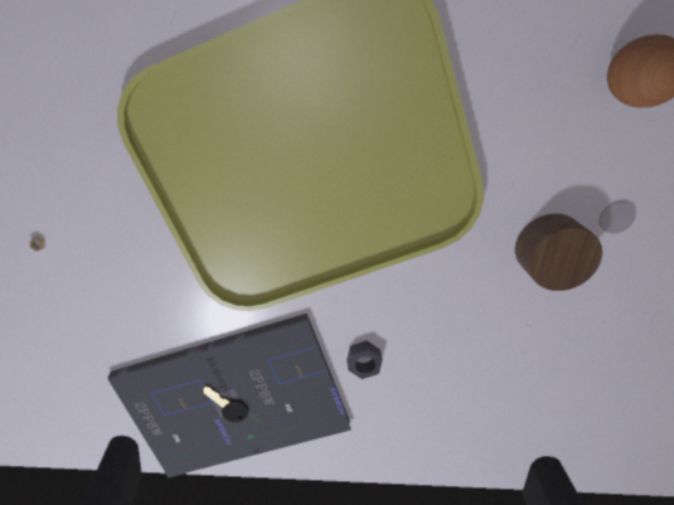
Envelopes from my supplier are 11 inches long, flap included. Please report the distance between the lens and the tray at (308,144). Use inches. Approximately 13.6 inches
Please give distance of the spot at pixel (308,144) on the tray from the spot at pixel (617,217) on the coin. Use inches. Approximately 9.1 inches
